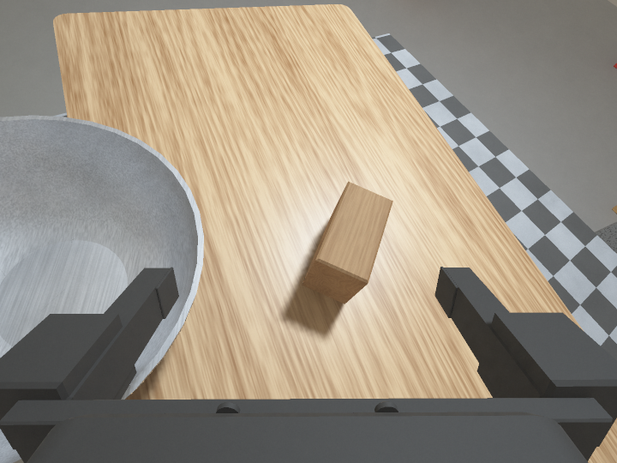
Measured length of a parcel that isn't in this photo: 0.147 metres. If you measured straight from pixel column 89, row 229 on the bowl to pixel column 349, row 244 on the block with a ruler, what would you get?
Looks like 0.176 metres.

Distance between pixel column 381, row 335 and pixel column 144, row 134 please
Around 0.25 metres.

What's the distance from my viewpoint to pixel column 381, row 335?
I'd estimate 0.227 metres.

